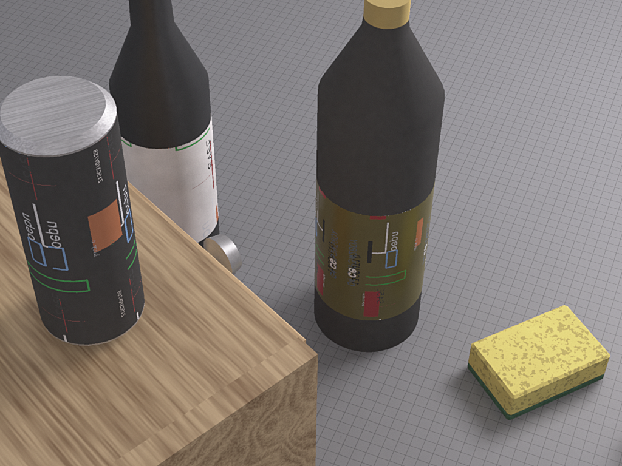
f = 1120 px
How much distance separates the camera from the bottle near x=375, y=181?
77.2 cm

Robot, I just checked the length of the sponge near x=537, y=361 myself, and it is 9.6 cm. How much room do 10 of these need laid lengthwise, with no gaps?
96 cm

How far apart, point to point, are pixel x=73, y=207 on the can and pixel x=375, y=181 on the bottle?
32 cm

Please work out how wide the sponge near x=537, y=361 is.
6.5 cm

